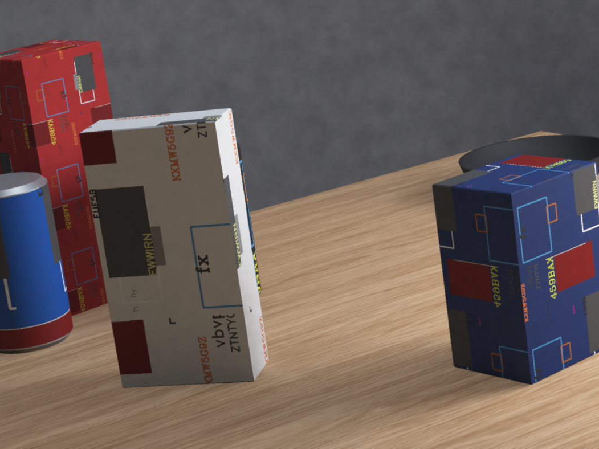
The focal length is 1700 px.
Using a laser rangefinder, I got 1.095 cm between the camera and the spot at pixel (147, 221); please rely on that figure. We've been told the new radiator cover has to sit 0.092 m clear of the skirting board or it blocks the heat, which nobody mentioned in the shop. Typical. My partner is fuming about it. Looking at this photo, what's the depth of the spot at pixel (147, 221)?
Roughly 1.095 m. The 1.095 cm figure must have the wrong number or unit.
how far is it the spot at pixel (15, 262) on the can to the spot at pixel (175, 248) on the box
0.173 m
